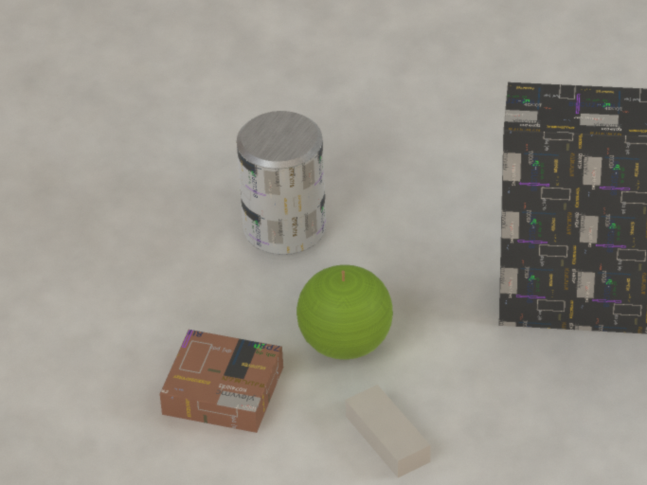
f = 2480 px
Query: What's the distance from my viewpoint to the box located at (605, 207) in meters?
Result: 2 m
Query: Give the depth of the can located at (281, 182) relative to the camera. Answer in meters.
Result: 2.1 m
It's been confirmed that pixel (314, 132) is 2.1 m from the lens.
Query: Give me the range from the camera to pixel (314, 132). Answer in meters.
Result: 2.1 m
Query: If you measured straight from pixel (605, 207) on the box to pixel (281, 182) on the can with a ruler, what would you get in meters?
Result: 0.3 m
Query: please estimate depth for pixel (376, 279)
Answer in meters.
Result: 2 m
